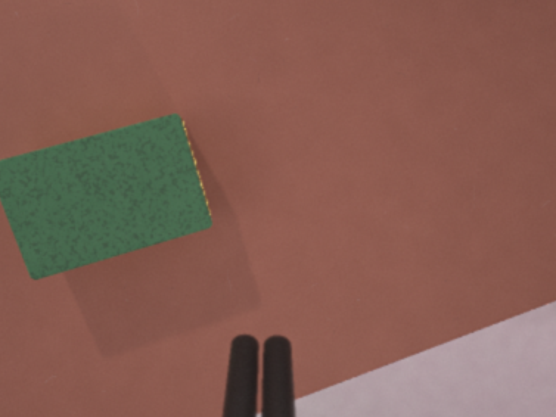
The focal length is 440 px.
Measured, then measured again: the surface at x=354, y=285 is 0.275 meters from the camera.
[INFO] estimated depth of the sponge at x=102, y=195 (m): 0.201
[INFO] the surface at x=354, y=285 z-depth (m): 0.275
